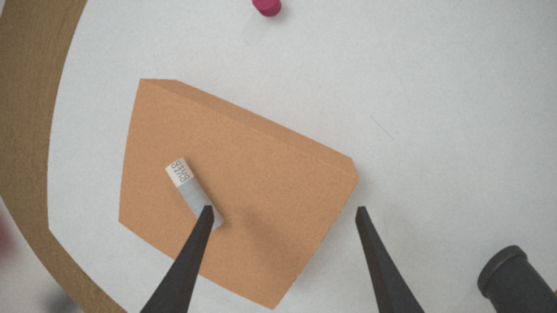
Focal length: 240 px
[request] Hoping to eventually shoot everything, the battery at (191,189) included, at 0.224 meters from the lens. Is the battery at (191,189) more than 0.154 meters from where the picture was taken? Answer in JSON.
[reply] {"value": true}
